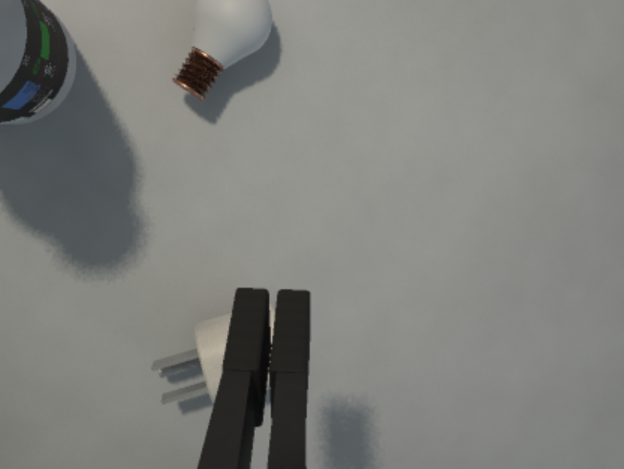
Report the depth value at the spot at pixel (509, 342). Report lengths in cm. 27.8 cm
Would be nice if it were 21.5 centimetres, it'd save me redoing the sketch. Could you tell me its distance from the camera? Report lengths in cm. 27.8 cm
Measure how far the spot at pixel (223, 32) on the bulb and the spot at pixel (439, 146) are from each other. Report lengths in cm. 9.9 cm
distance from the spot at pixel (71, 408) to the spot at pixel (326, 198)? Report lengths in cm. 12.6 cm
